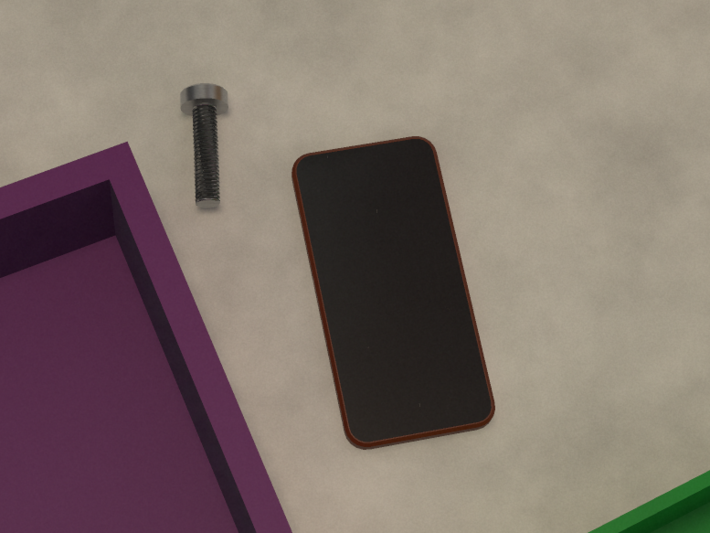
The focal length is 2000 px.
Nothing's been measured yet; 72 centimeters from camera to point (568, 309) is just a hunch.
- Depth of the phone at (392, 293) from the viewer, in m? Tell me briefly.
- Estimated at 0.934 meters.
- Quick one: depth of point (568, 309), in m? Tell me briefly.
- Approximately 0.947 meters.
